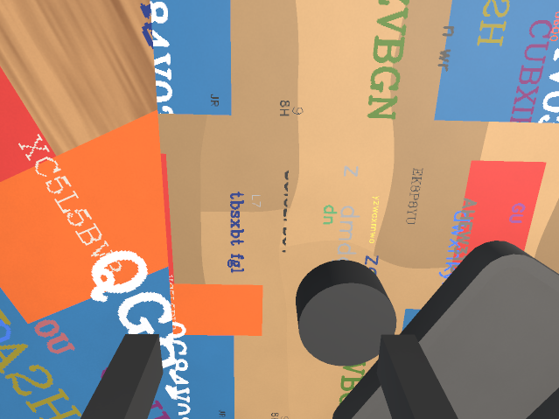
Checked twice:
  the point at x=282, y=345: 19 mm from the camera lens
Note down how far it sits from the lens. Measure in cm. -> That 19 mm doesn't fit this picture. I'd estimate 19.4cm.
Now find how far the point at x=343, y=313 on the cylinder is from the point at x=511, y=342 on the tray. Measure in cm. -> 9cm
